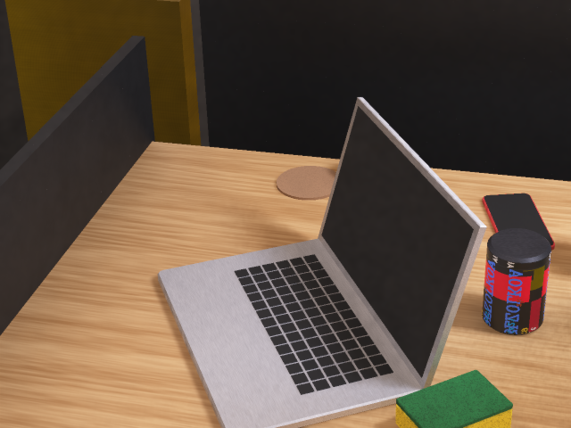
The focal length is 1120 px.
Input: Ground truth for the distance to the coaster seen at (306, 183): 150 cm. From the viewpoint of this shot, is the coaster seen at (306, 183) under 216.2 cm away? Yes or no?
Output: Yes.
